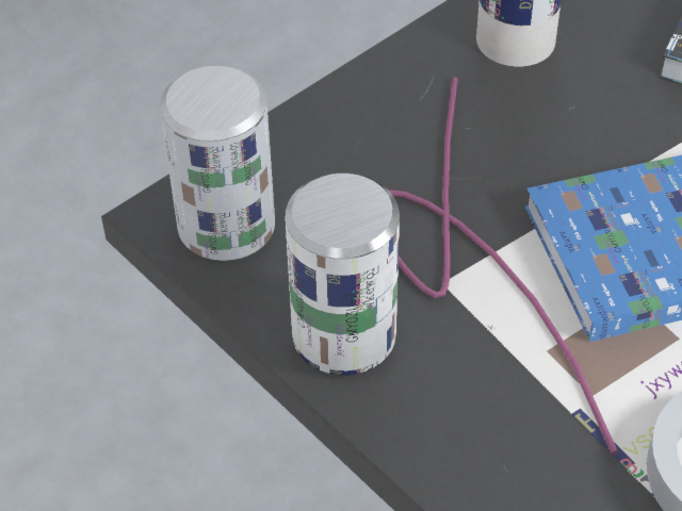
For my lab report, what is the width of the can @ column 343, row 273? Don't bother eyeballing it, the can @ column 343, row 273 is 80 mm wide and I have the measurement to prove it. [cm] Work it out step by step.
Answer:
Real span ≈ 8.0 cm (from the question)
Answer: 8.0 cm
